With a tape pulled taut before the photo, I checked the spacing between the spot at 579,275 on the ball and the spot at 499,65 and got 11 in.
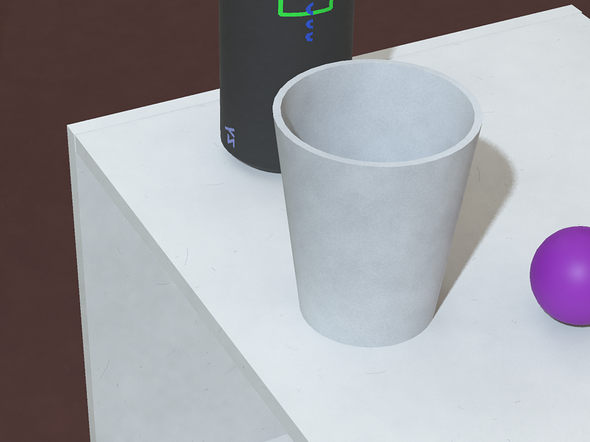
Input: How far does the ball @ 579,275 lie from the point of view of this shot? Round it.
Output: Depth: 30 in.
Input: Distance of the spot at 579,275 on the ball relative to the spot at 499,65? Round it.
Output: You said it's 11 in.
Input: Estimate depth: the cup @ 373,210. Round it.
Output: Depth: 28 in.
